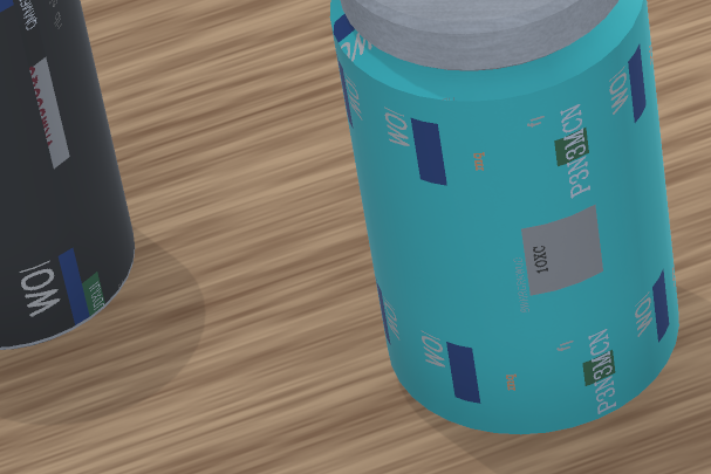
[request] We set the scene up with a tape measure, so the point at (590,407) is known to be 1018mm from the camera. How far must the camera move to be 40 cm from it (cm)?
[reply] 61.8 cm
